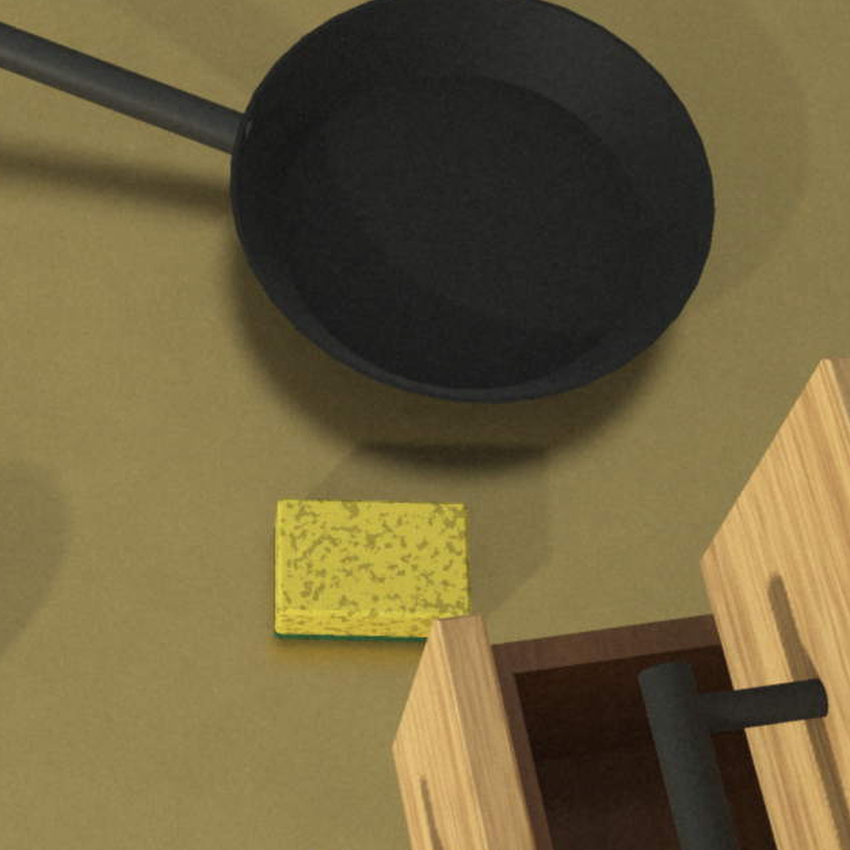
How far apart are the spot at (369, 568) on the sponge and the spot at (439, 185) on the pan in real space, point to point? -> 23.1 centimetres.
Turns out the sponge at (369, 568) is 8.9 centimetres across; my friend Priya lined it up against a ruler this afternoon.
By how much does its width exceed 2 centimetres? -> 6.9 centimetres.
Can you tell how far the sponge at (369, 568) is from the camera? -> 100.6 centimetres.
